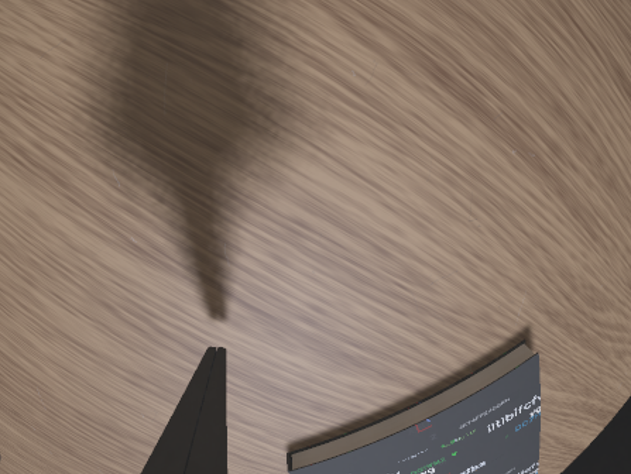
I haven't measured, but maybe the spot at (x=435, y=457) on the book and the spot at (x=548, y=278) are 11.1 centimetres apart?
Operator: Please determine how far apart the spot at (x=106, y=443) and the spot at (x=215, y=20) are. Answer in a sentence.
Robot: The segment joining the spot at (x=106, y=443) and the spot at (x=215, y=20) has a length of 25.7 centimetres.
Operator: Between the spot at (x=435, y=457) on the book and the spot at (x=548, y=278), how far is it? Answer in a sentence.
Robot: As the crow flies, the spot at (x=435, y=457) on the book to the spot at (x=548, y=278) is 12.8 centimetres.
